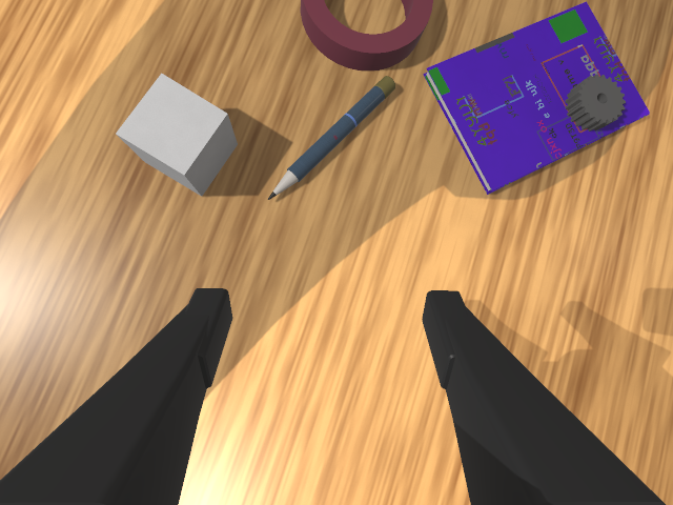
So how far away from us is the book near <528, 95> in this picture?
33.5 centimetres

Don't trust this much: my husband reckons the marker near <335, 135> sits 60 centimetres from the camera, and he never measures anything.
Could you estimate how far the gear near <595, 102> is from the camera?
32.3 centimetres

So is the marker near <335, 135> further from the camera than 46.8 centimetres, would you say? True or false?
false

